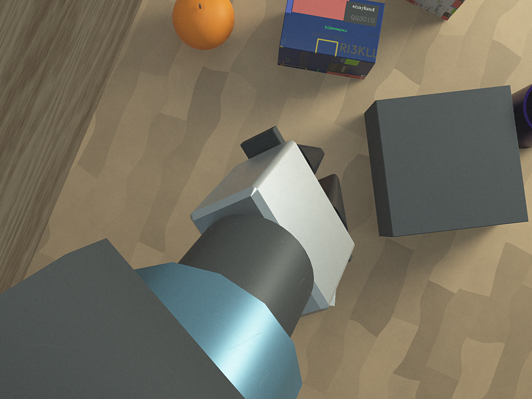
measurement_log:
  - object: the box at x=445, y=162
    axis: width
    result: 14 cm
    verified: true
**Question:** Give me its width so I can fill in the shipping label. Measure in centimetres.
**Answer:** 14 cm

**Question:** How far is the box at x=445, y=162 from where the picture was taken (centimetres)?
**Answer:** 56 cm

